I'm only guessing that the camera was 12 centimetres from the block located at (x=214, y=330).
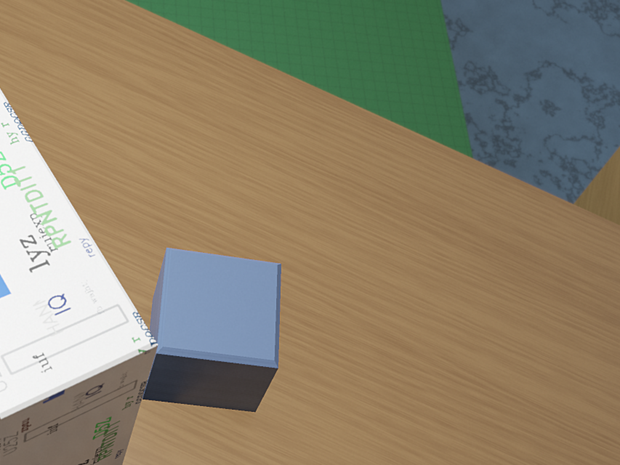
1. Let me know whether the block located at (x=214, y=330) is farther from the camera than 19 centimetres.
Yep.
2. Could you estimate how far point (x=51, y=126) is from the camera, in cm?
33
